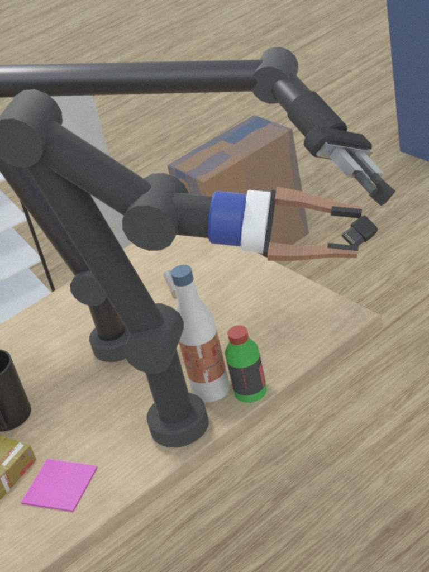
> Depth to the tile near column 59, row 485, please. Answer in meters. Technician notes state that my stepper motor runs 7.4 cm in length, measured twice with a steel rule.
1.48
